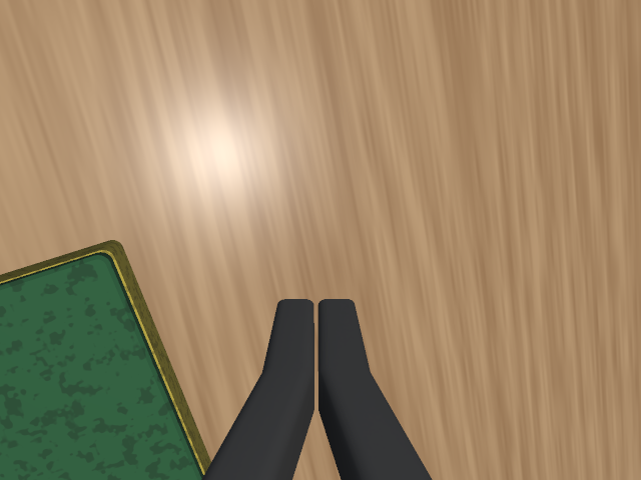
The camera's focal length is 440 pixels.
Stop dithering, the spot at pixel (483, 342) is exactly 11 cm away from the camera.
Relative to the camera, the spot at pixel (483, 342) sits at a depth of 11 cm.
